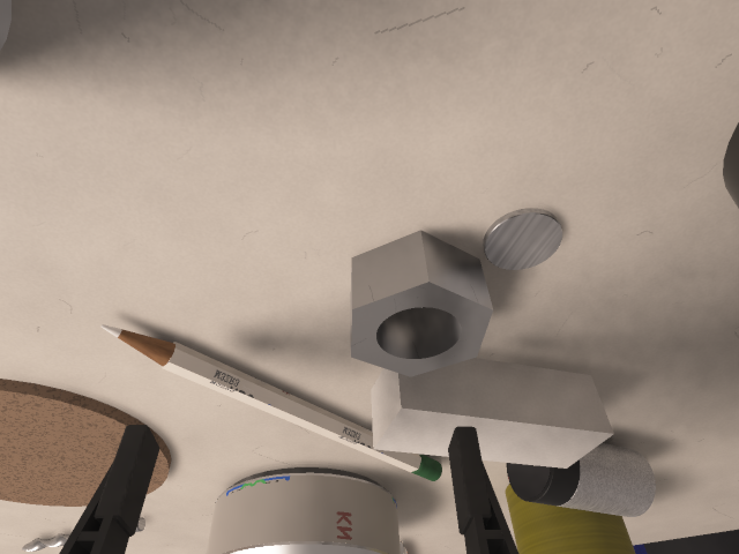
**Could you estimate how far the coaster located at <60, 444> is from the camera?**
18.1 cm

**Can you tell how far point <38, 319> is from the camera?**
13.7 cm

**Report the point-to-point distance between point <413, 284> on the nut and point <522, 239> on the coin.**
3.1 cm

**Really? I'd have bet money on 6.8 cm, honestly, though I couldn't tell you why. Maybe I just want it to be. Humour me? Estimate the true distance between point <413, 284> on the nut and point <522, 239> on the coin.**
3.1 cm

